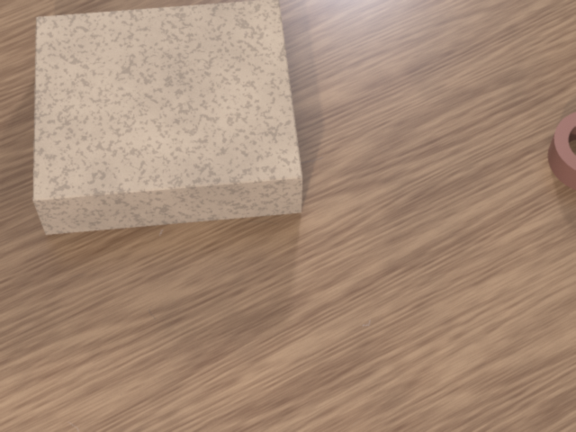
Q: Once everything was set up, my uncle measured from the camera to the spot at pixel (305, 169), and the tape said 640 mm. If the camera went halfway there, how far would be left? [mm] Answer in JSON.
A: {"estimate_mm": 320}
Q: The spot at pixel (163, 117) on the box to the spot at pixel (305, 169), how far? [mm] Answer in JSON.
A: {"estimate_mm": 90}
